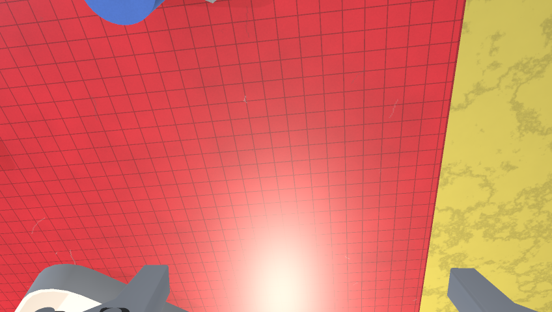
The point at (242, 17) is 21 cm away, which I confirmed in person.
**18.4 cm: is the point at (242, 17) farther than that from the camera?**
yes

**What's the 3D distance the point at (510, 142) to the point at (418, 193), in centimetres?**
111.9 cm

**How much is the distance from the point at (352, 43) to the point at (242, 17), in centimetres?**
6.2 cm

